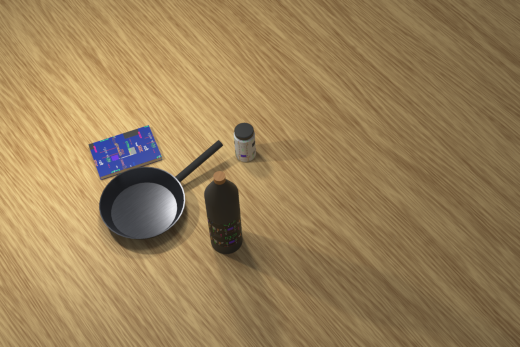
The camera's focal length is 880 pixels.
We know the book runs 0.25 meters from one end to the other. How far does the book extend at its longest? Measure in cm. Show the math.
Physical size ≈ 25.0 cm (given)
No estimate is needed, so the answer is 25.0 cm.
